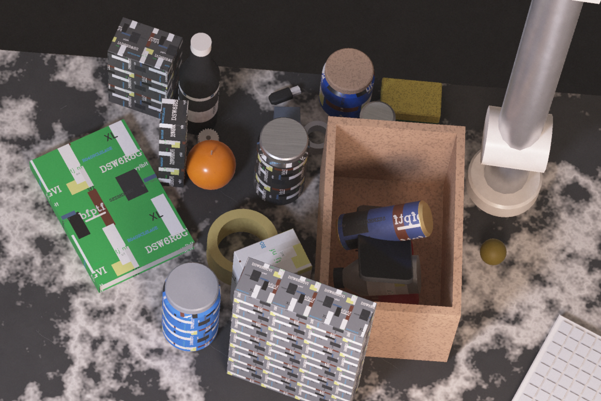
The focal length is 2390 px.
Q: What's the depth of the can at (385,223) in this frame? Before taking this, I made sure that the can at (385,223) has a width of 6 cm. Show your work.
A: Actual size = 6.0 cm (given)
Opposite edges: (381, 207), (386, 240)
Apparent size = sqrt((386 - 381)^2 + (240 - 207)^2) = 33 px
Depth = focal length * actual size / apparent size = 2390 * 6.0 / 33 = 434.5 cm
